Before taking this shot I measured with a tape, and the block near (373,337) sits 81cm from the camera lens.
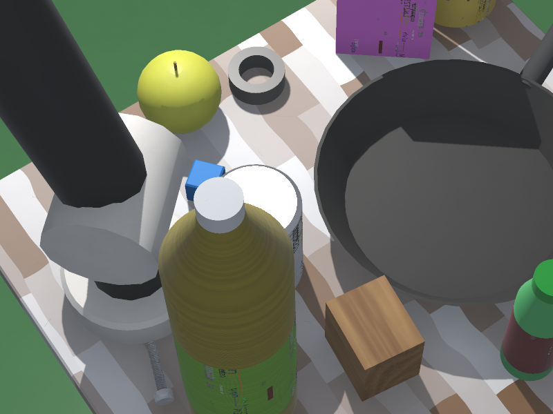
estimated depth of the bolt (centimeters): 84.2
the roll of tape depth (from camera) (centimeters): 96.9
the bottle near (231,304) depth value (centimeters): 66.4
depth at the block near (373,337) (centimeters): 81
